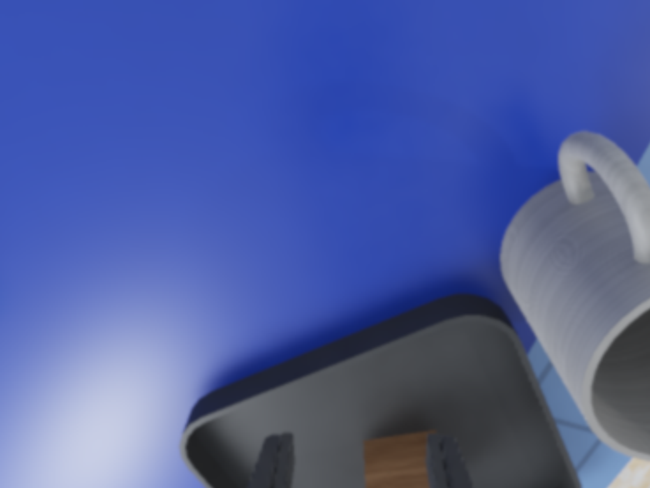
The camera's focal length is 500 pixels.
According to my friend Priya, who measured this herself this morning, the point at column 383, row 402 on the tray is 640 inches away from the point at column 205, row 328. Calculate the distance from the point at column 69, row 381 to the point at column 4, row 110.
6 inches or so.
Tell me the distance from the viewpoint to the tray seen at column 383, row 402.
Approximately 11.3 inches.
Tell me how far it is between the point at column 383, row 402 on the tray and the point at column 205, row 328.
Roughly 4.3 inches. The 640 inches figure must have the wrong number or unit.
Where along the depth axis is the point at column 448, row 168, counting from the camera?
Estimated at 9 inches.
